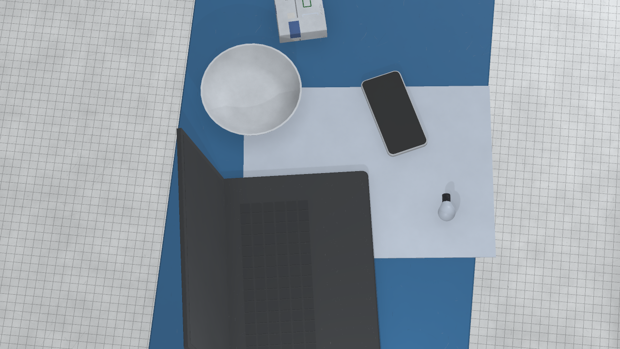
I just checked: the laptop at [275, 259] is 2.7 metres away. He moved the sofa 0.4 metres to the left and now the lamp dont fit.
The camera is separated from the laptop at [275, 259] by 2.7 metres.
